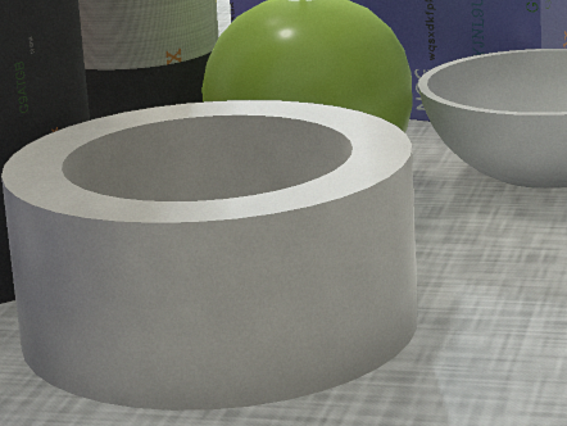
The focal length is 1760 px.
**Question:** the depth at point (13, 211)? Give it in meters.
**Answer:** 0.441

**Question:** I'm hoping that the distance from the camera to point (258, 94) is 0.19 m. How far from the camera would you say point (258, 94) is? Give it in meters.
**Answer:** 0.546

